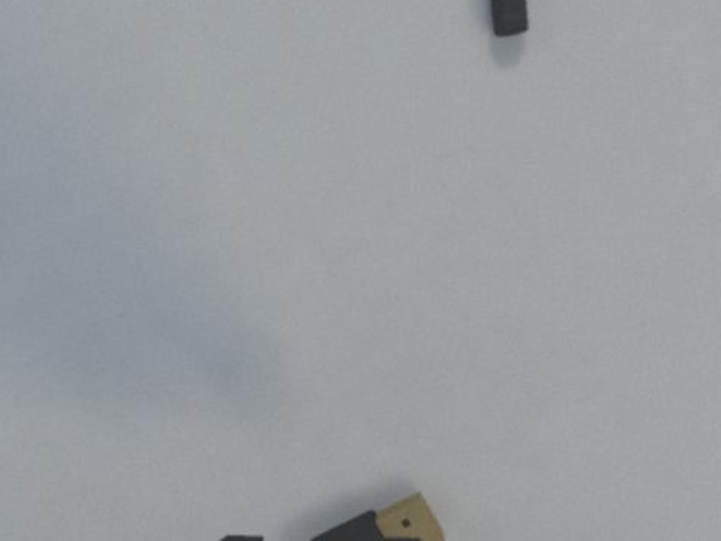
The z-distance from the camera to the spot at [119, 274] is 15 cm.
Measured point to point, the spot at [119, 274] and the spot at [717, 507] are 14.7 cm apart.
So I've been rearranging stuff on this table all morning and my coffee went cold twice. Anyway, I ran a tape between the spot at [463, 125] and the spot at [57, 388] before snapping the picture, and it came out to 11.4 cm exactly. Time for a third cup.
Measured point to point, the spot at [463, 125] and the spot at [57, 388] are 11.4 cm apart.
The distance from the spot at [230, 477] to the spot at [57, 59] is 10.4 cm.
